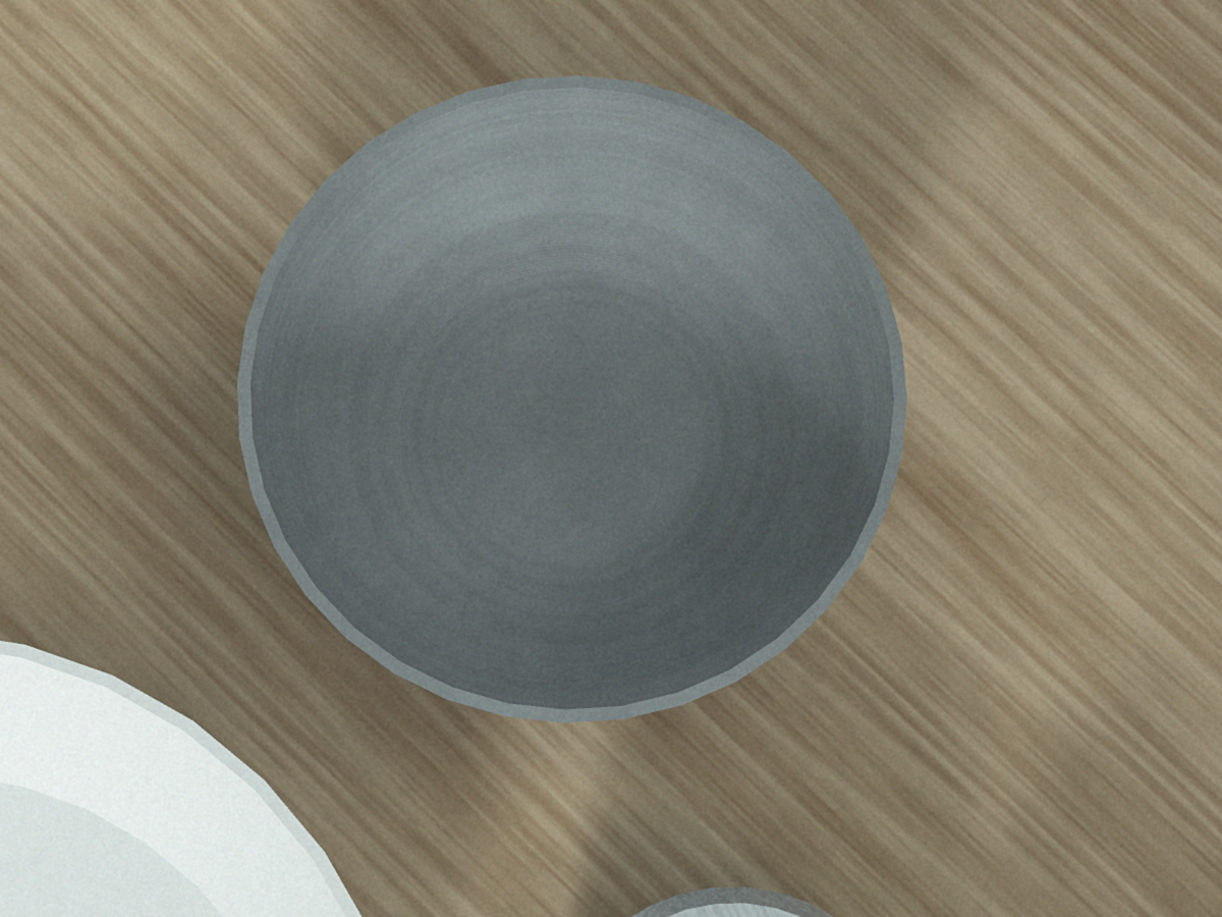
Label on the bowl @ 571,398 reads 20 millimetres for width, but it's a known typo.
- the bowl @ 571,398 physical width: 153 millimetres
